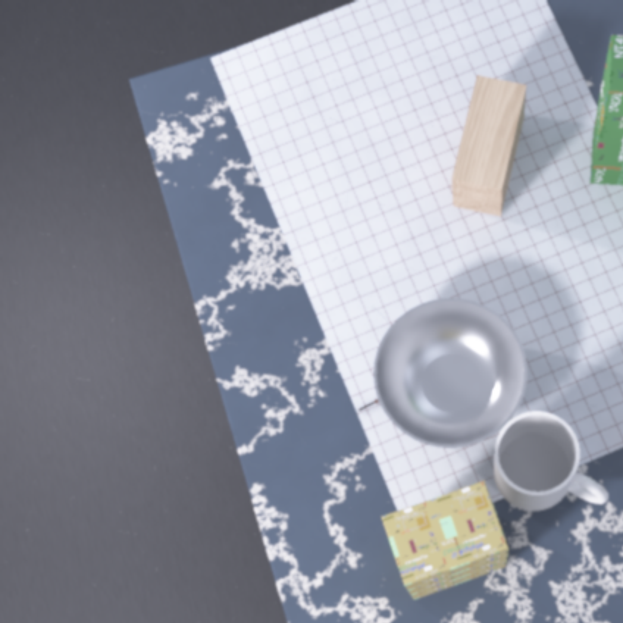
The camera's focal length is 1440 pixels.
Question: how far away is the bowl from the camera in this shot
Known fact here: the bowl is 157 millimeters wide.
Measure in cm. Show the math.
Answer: Physical size = 15.7 cm (from the question)
Edges: (373, 373), (526, 373)
Size in pixels = 526 − 373 = 153 px
Distance = focal length × physical size / size in pixels = 1440 × 15.7 / 153 = 147.8 cm
